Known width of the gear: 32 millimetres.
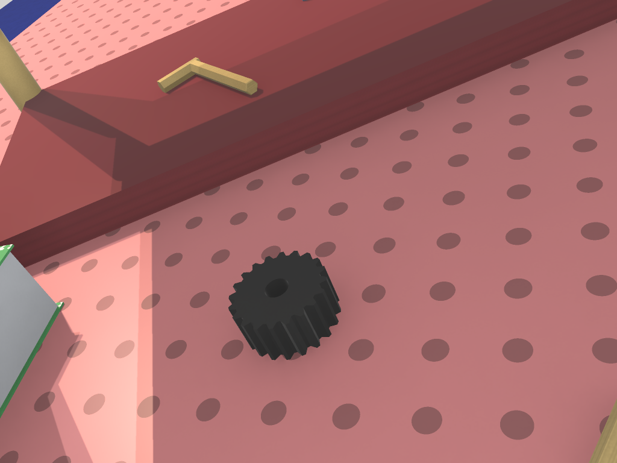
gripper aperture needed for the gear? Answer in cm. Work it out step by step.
True size = 3.2 cm (from the question)
So the width is 3.2 cm.
